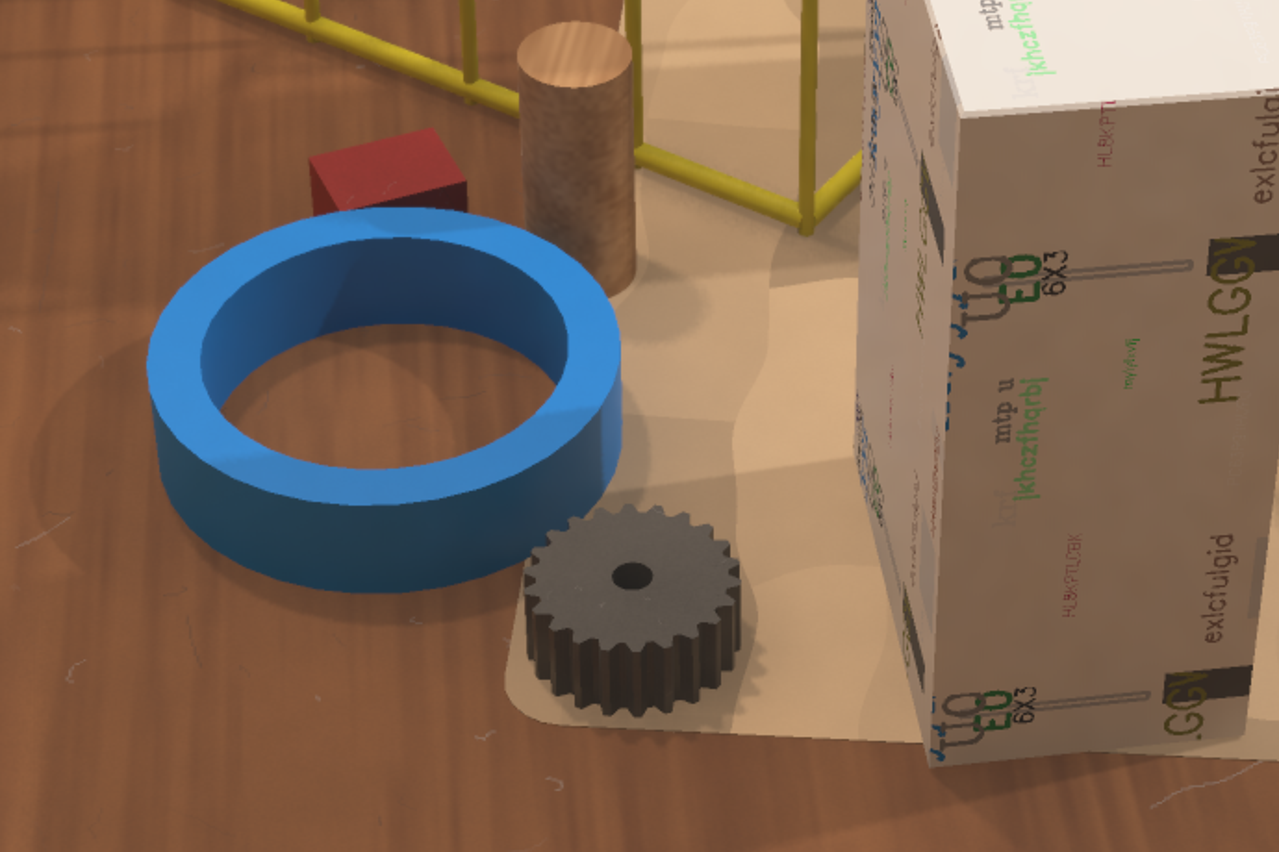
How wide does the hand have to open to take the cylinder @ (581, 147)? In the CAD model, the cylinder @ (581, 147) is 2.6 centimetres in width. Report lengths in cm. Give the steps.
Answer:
True size ~ 2.6 cm (from the question)
Answer: 2.6 cm
